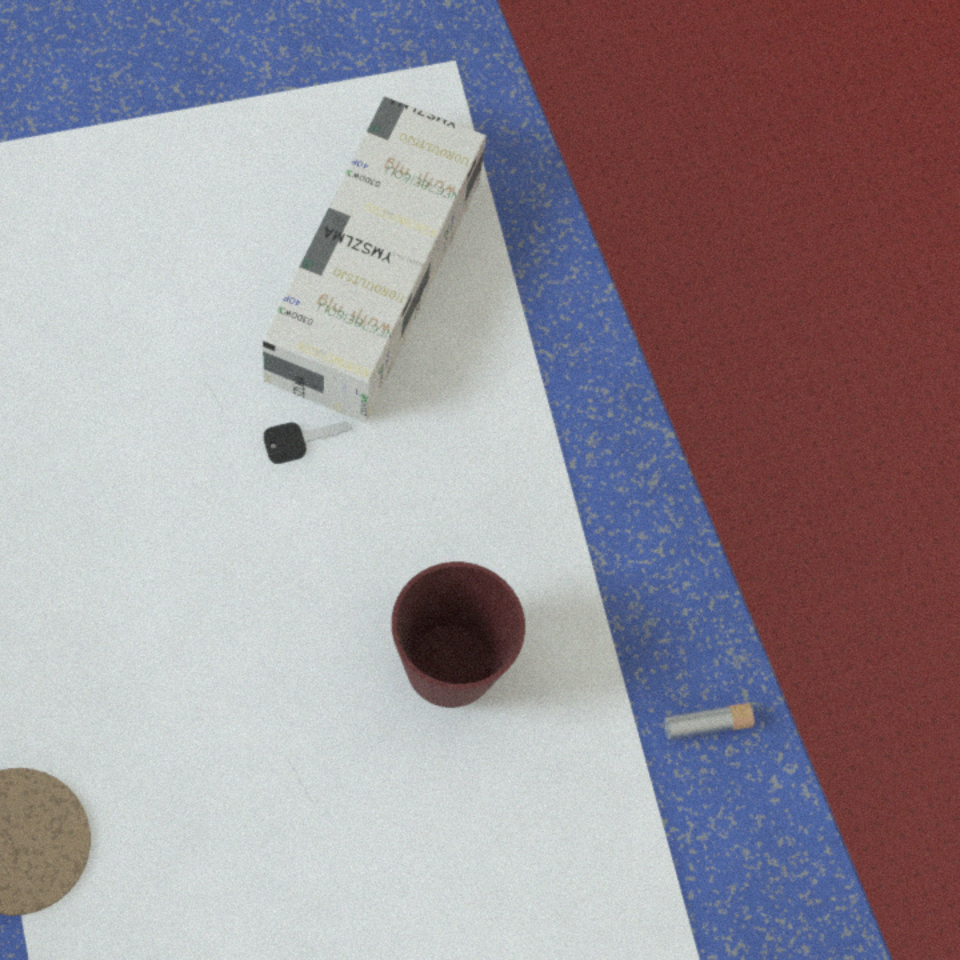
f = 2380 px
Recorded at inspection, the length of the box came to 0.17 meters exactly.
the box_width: 0.07 meters
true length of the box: 0.17 meters
